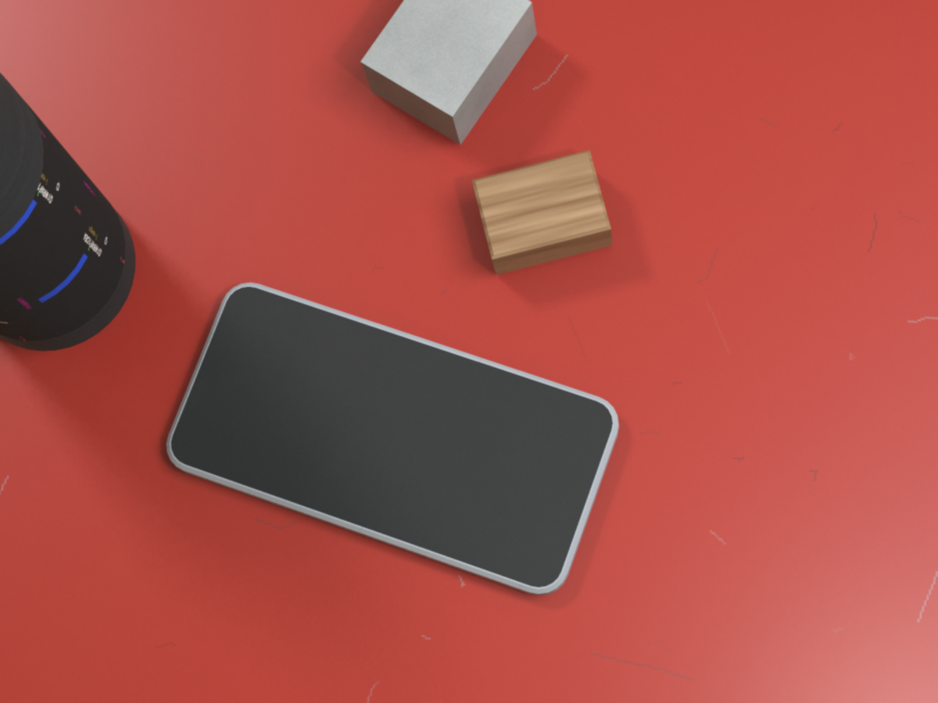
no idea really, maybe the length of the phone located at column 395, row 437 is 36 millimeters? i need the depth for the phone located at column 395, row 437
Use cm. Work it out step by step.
Real size ≈ 15.1 cm
Edge pixels: (196, 365), (592, 505)
Size in the image = √((592 - 196)² + (505 - 365)²) = 420 px
Focal length ≈ 2000 px
Depth = focal length · real size / size in the image = 2000 · 15.1 / 420 = 71.9 cm
